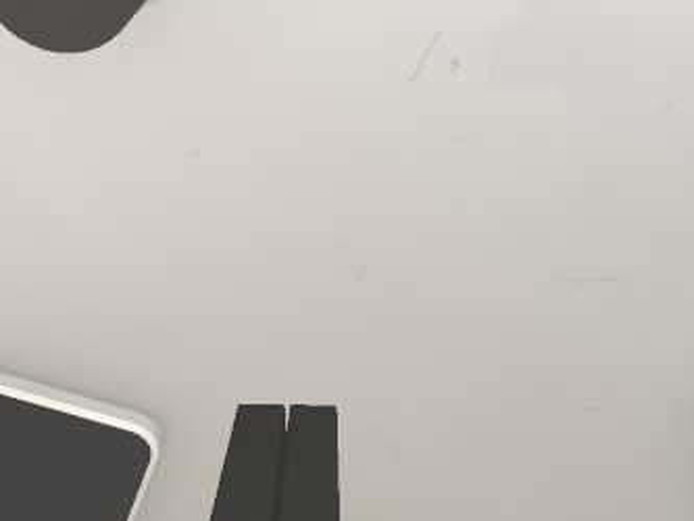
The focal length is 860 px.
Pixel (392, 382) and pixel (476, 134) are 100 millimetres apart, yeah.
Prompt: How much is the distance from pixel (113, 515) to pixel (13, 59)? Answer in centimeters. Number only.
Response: 17.8

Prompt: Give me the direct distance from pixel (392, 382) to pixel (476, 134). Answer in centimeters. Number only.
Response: 10

